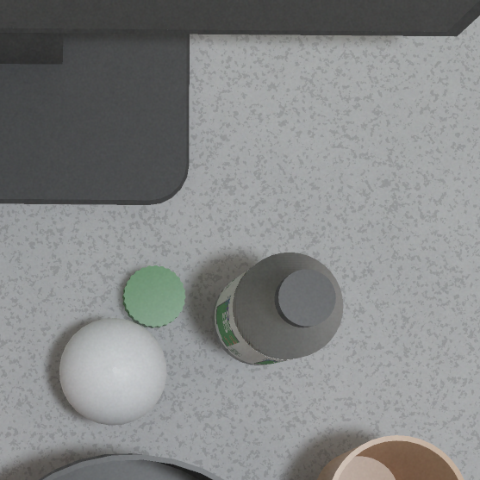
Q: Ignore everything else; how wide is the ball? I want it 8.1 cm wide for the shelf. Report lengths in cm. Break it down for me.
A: Distance from the camera ≈ 83.7 cm
Edges: (59, 371), (165, 371)
Span in the image = 165 - 59 = 106 px
Focal length ≈ 1380 px
Physical span = distance from the camera * span in the image / focal length = 83.7 * 106 / 1380 = 6.4 cm
